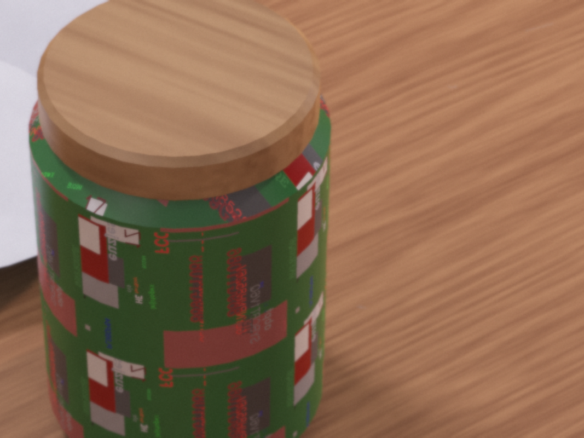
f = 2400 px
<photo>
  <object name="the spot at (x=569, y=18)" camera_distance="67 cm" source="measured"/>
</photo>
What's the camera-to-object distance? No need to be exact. No need to estimate: it's 67 cm.
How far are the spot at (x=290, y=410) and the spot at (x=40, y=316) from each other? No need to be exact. Straight line: 8 cm.
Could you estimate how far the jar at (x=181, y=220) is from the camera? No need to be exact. 48 cm.
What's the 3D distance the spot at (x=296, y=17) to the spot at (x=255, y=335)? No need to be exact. Straight line: 18 cm.
